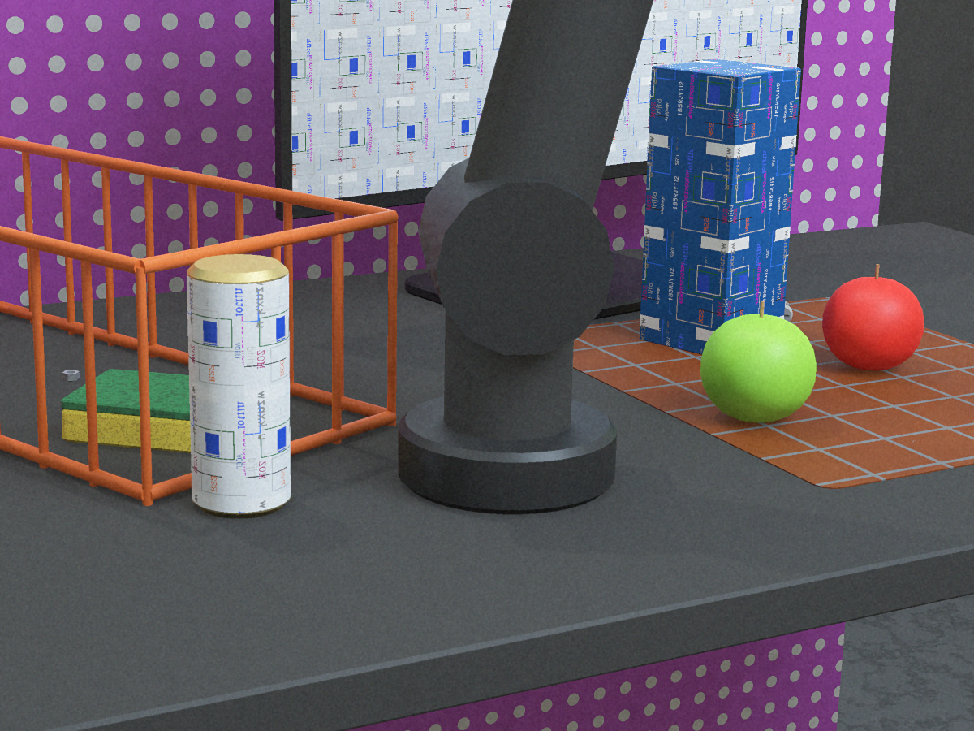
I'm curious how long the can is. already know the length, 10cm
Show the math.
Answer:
Actual size = 10.0 cm (given)
No estimate is needed, so the answer is 10.0 cm.
